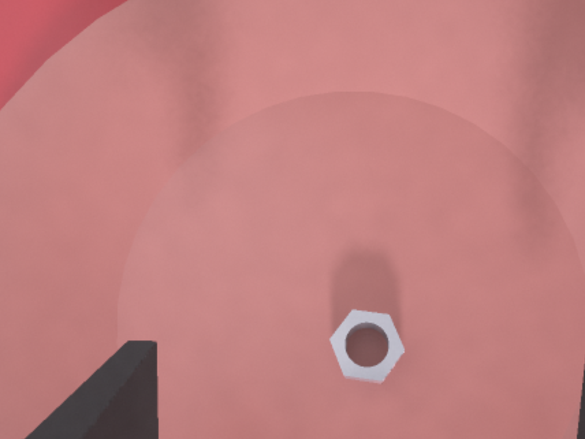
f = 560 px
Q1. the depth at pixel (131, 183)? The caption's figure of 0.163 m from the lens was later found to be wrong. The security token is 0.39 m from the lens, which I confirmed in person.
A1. approx. 0.168 m

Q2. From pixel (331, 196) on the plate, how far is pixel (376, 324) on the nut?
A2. approx. 0.041 m

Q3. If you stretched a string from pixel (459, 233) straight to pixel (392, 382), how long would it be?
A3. approx. 0.044 m

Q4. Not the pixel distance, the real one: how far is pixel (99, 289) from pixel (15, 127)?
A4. approx. 0.052 m

